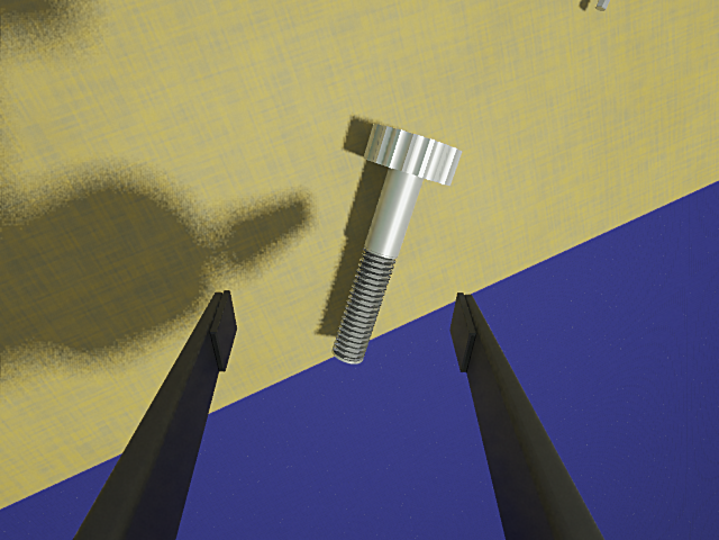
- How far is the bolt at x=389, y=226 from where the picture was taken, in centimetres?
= 23.7
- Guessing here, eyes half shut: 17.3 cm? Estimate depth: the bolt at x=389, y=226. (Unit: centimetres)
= 23.7
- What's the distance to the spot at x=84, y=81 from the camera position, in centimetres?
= 20.5
